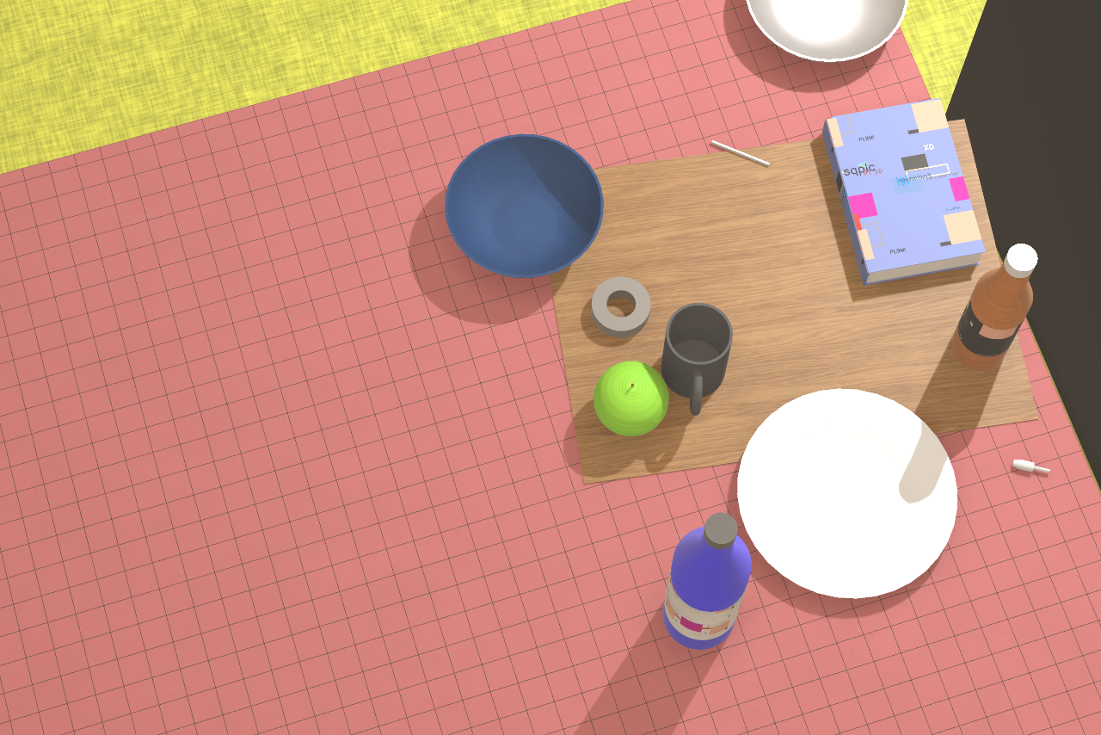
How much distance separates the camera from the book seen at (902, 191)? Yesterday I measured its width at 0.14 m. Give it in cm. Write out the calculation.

Physical span = 14.0 cm, as given
Edge pixels: (842, 207), (962, 175)
Apparent span = √((962 − 842)² + (207 − 175)²) = 124 px
Focal length ≈ 2190 px
Distance = focal length × physical span ÷ apparent span = 2190 × 14.0 ÷ 124 = 247.3 cm
